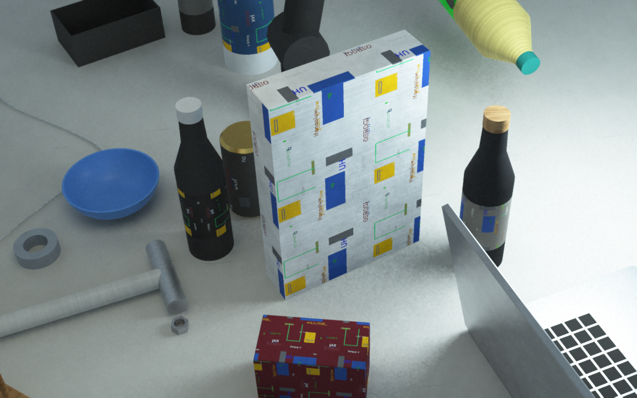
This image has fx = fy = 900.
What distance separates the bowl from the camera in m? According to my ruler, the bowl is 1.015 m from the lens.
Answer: 1.015 m.
